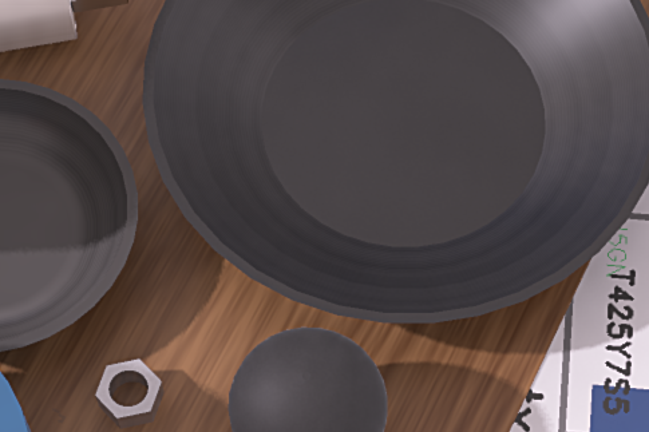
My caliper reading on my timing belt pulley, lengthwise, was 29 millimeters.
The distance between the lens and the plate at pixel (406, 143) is 567 millimeters.
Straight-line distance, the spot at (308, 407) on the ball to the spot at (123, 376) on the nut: 68 millimeters.
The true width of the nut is 18 millimeters.
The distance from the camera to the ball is 495 millimeters.
